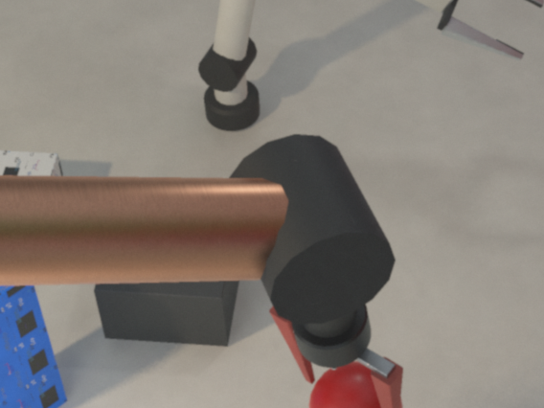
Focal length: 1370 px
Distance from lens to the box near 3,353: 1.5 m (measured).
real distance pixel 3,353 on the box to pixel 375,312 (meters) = 0.468
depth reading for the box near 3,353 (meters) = 1.5
